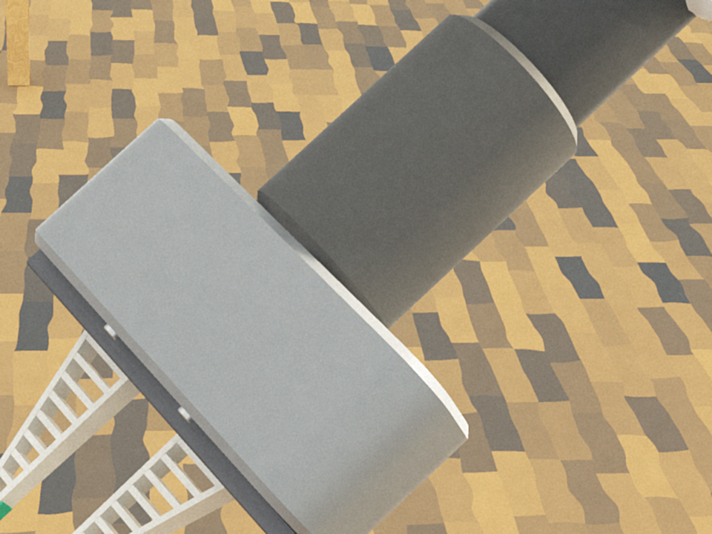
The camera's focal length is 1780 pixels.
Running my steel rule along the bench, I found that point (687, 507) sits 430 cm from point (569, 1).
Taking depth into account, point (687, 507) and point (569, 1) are 430 cm apart.
